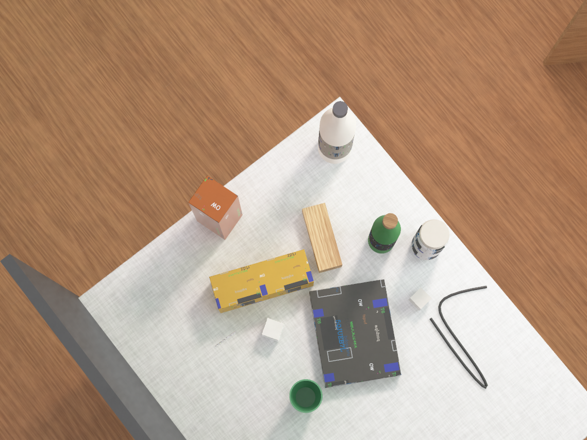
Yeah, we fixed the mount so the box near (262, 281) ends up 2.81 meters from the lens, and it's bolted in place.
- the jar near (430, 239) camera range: 2.74 meters
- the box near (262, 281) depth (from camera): 2.81 meters
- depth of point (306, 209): 2.89 meters
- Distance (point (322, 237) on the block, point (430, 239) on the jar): 0.31 meters
